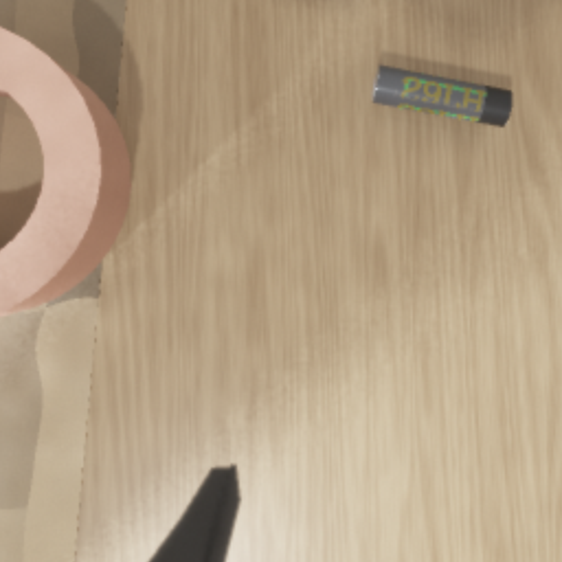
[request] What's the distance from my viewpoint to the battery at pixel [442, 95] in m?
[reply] 0.288
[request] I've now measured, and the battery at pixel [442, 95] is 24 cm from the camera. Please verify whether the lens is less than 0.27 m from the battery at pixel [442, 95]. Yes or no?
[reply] yes
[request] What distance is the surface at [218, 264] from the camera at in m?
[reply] 0.261
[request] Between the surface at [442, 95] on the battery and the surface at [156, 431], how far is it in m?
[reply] 0.164
